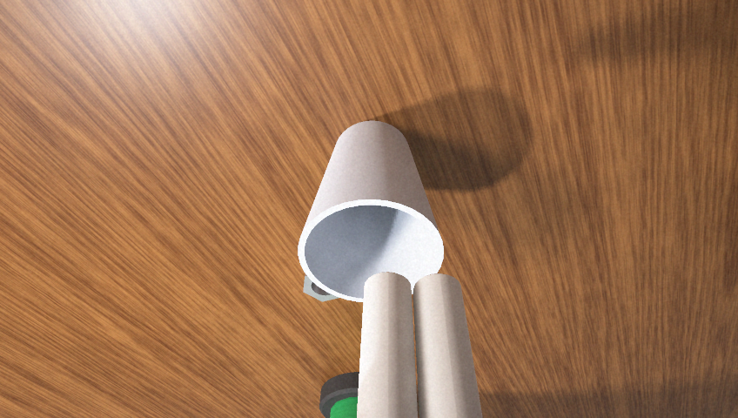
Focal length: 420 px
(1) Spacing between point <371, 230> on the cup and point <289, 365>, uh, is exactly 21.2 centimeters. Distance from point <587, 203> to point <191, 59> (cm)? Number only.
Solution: 23.3
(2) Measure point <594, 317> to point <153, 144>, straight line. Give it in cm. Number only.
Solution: 32.8
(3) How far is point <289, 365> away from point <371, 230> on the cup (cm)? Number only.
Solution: 21.2
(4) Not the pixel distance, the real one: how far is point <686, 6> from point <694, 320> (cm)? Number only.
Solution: 25.1
